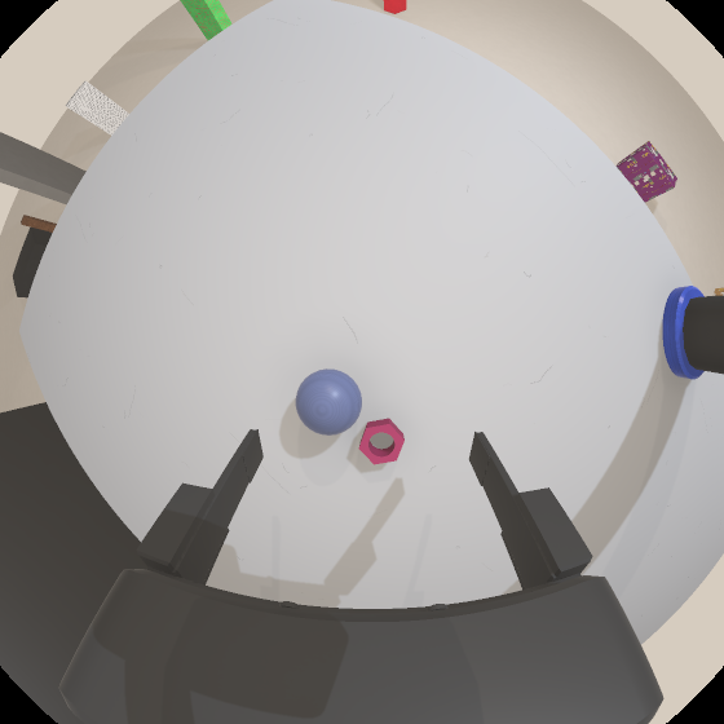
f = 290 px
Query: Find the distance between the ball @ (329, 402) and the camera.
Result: Approximately 15.4 centimetres.
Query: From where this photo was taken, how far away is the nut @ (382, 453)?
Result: Maybe 18.7 centimetres.
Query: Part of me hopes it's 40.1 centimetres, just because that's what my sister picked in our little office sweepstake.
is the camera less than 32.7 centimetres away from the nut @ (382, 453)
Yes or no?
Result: Yes.
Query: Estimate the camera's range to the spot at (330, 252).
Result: Roughly 18.6 centimetres from the viewpoint.
